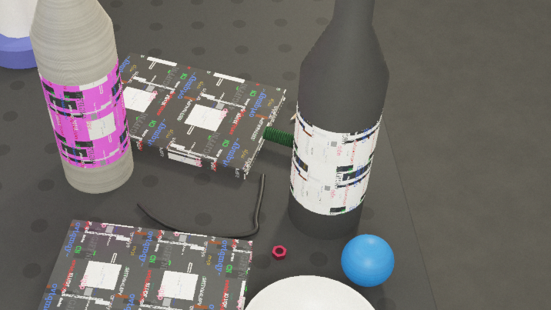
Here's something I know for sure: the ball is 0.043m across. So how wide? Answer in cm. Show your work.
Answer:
Actual size = 4.3 cm (from the question)
No estimate is needed, so the answer is 4.3 cm.
